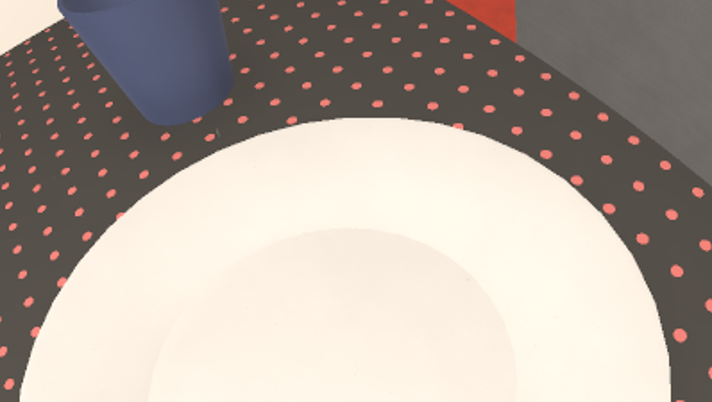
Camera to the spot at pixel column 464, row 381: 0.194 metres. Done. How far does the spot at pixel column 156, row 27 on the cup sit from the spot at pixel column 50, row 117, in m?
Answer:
0.134
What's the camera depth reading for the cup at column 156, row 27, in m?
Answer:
0.259
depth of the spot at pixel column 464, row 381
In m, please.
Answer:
0.194
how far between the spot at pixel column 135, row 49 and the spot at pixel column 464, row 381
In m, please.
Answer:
0.203
